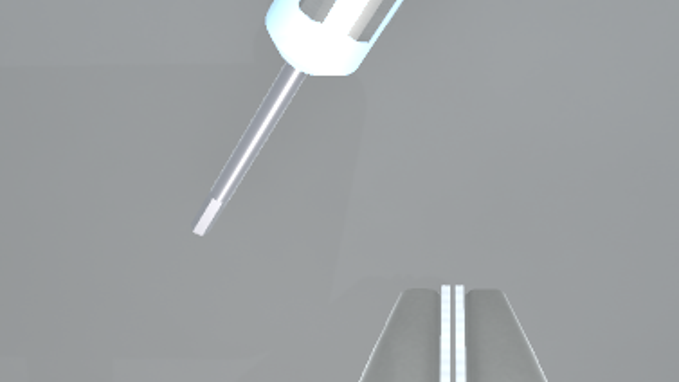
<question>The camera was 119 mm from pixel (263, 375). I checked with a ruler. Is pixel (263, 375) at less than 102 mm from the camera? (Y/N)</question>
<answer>N</answer>
